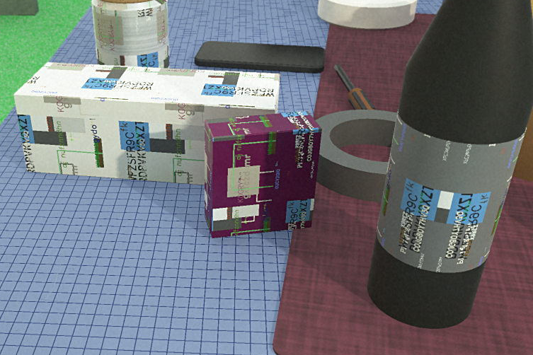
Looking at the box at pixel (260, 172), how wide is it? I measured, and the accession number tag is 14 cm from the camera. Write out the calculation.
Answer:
Distance ≈ 40.8 cm
Edge pixels: (204, 179), (317, 169)
Apparent size = sqrt((317 - 204)^2 + (179 - 169)^2) = 113 px
Focal length ≈ 620 px
True size = distance * apparent size / focal length = 40.8 * 113 / 620 = 7.4 cm
